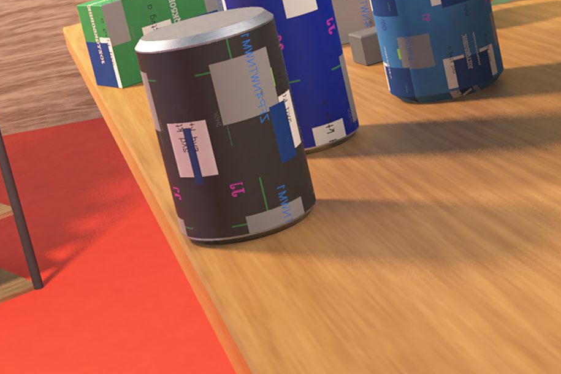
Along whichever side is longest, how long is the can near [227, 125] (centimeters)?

12.2 centimeters

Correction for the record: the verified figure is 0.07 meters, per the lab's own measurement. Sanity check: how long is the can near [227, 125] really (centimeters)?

7 centimeters

